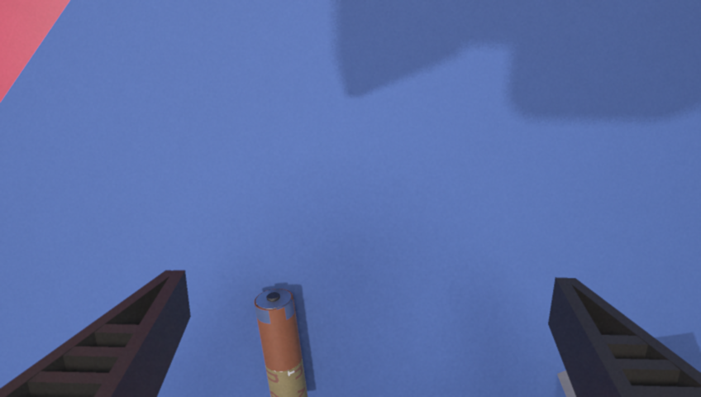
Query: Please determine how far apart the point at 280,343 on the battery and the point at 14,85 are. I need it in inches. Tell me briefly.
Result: The distance is about 4.9 inches.
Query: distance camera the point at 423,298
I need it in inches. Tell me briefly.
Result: 9.4 inches.
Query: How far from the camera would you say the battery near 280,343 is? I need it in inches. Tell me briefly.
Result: I'd estimate 9.1 inches.
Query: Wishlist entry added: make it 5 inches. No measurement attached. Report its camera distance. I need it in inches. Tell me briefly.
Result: The battery near 280,343 sits about 9.1 inches away.
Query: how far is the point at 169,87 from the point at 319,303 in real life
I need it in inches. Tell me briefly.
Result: 3.8 inches or so.
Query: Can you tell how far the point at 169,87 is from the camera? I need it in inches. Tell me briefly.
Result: Looks like 8.2 inches.
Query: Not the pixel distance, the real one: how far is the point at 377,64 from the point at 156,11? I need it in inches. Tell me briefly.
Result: roughly 2.8 inches
